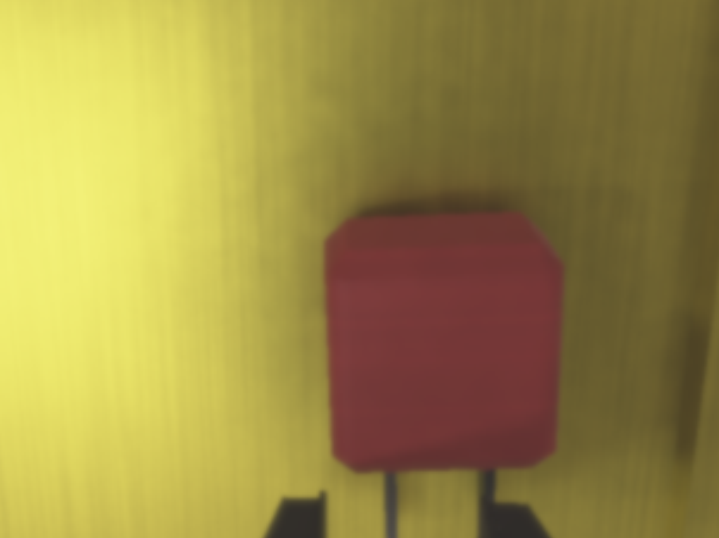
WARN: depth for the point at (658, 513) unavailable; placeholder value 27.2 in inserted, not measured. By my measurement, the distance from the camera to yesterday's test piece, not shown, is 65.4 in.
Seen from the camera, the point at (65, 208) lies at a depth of 5.6 in.
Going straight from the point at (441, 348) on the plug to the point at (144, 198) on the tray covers 1.7 in.
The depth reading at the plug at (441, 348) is 5.1 in.
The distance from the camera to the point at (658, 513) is 6.2 in.
